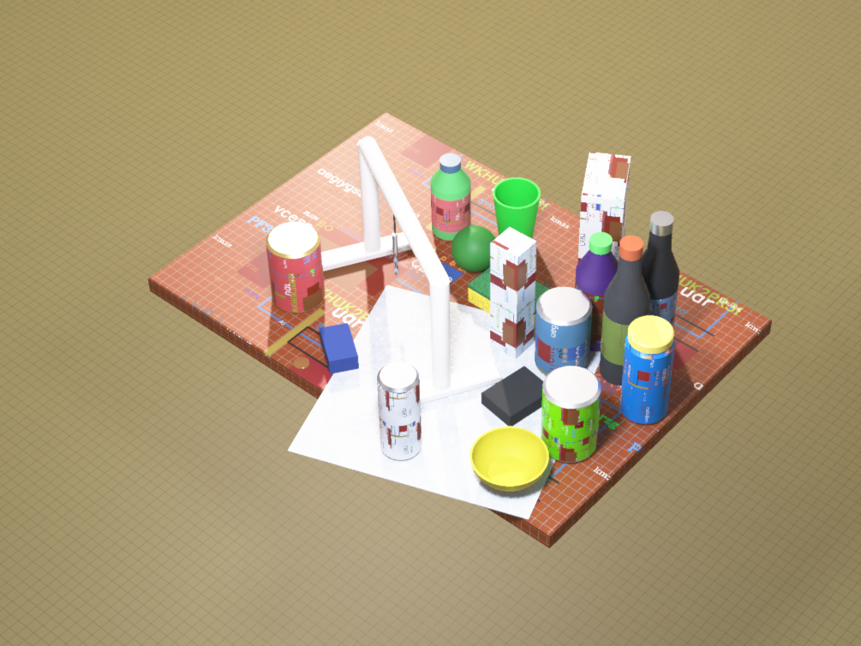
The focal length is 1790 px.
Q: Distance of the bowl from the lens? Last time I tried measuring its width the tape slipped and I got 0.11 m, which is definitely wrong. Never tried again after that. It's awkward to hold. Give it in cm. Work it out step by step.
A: Real size: about 10.0 cm
Endpoints: (469, 459), (547, 459)
Apparent size = 547 - 469 = 78 px
Distance = focal length * real size / apparent size = 1790 * 10.0 / 78 = 229.5 cm
